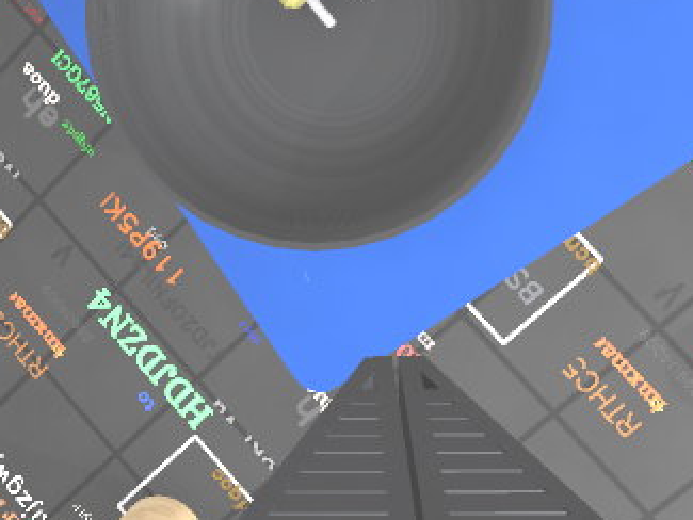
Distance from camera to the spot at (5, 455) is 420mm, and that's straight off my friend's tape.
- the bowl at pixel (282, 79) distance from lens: 358mm.
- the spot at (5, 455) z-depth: 420mm.
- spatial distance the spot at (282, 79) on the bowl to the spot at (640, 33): 140mm.
